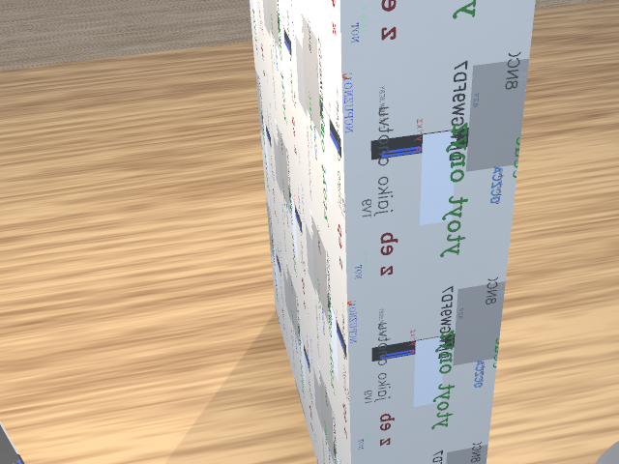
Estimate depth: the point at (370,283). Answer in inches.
10.7 in

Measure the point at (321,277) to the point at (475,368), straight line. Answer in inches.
2.5 in

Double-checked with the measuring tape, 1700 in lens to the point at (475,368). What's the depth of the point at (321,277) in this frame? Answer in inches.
12.6 in

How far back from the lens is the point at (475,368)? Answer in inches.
Roughly 11.9 in. The 1700 in figure must have the wrong number or unit.

